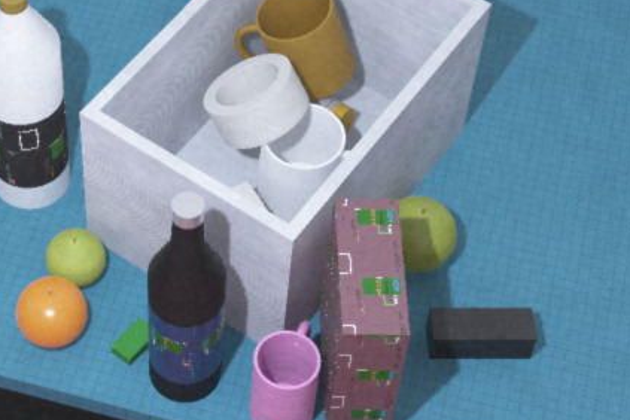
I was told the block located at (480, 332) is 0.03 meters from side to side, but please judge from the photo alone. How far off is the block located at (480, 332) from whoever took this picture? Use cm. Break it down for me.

True span ≈ 5.3 cm
Edge pixels: (481, 307), (481, 358)
Apparent span = 358 − 307 = 51 px
Focal length ≈ 1630 px
Distance from the camera = focal length × true span ÷ apparent span = 1630 × 5.3 ÷ 51 = 169.4 cm
